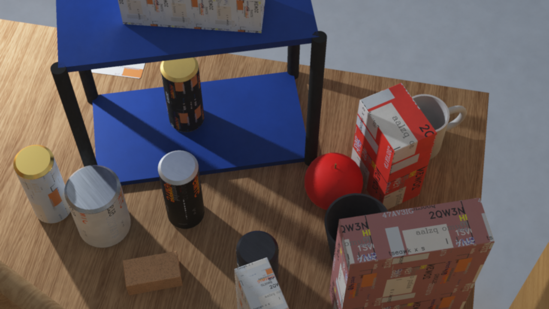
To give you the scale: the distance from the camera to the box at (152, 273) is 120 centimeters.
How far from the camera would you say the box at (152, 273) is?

120 centimeters

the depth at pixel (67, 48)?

107.2 centimeters

